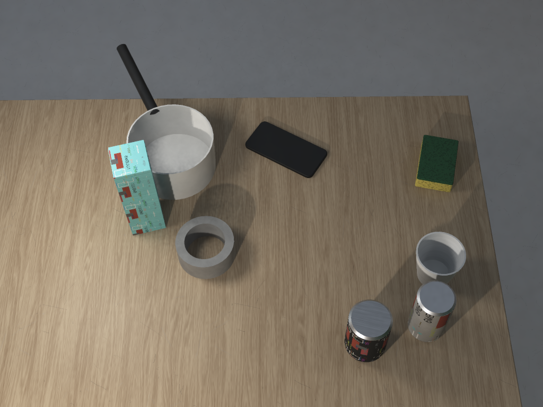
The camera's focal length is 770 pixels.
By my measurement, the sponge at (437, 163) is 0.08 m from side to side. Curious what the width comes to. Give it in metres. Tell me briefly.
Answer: 0.08 m wide.
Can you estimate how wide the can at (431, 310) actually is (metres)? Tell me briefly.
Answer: 0.07 m
